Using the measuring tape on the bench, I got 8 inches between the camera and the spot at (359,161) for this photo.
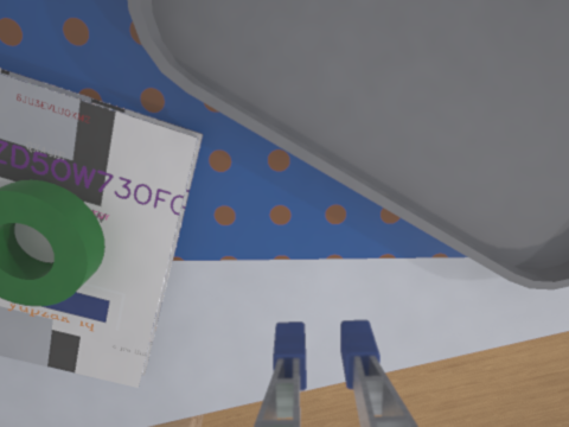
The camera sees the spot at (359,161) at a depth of 8 inches.
